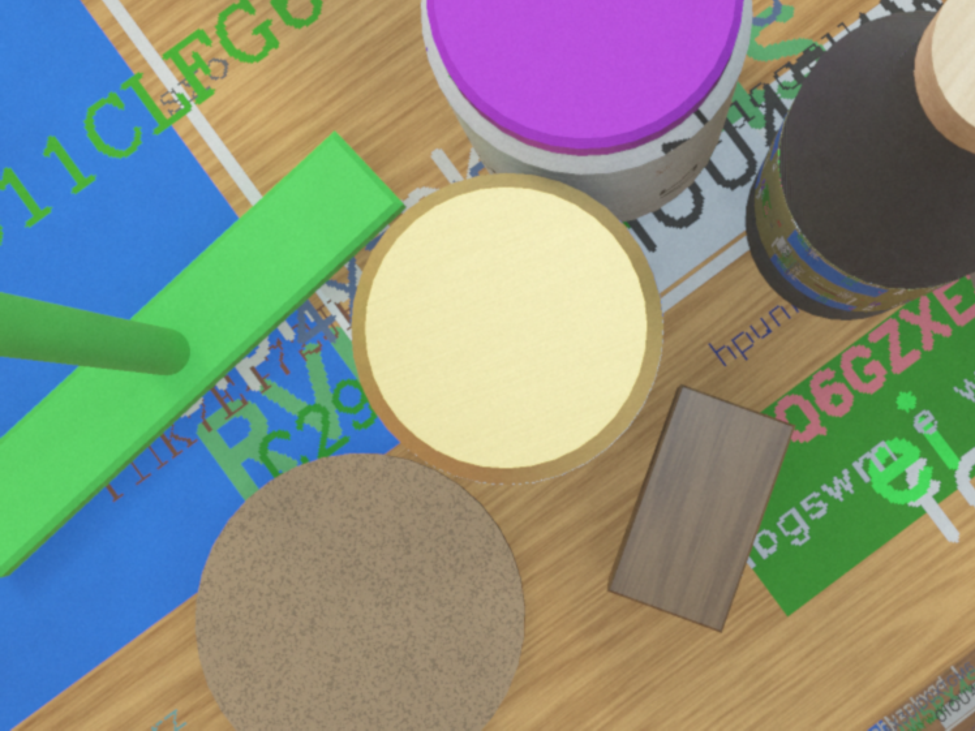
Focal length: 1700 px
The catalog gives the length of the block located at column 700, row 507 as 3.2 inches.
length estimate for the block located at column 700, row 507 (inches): 3.2
